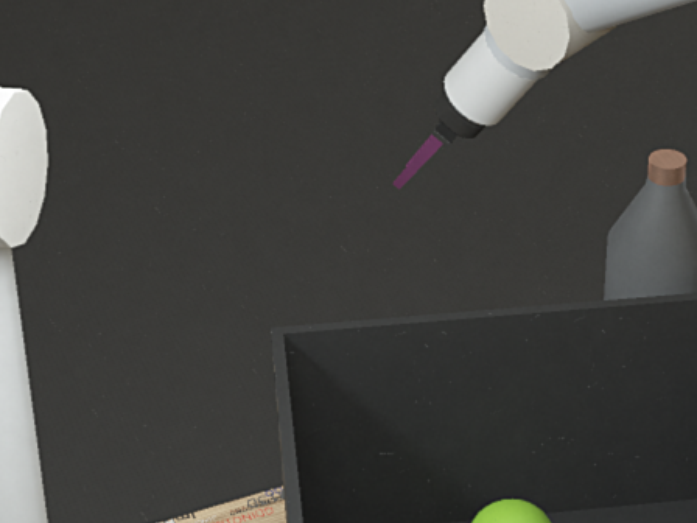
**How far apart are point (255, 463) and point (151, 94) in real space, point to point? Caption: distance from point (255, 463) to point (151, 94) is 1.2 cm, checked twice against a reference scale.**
I think there's been a mix-up: it looks like 1.2 m, not 1.2 cm.

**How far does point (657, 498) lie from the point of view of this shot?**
Approx. 1.54 m.

